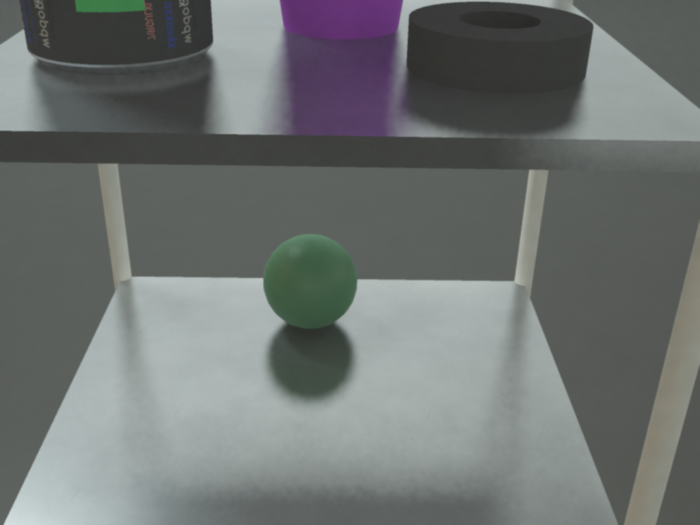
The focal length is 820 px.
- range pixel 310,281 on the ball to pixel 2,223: 29 inches
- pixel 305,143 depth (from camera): 10.1 inches
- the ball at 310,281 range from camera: 18.2 inches
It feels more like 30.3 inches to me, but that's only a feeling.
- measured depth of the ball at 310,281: 18.2 inches
